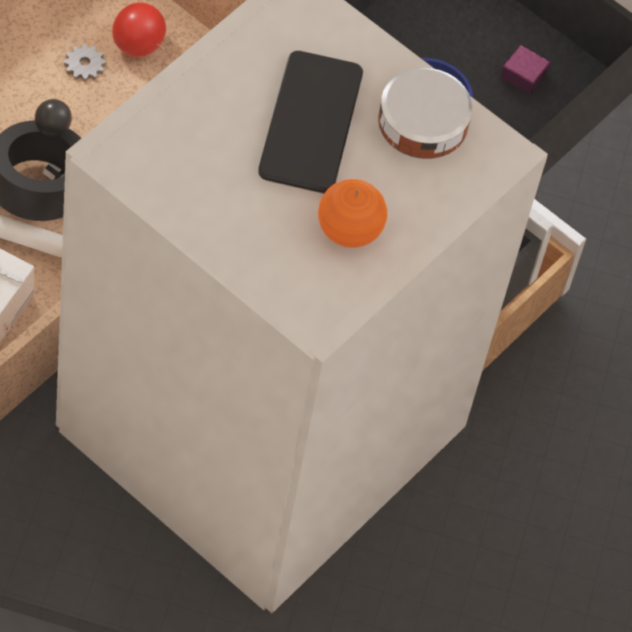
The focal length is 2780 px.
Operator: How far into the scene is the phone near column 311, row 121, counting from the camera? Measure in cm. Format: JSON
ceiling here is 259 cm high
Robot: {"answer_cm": 261}
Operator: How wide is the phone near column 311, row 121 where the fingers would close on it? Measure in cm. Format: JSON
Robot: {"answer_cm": 7}
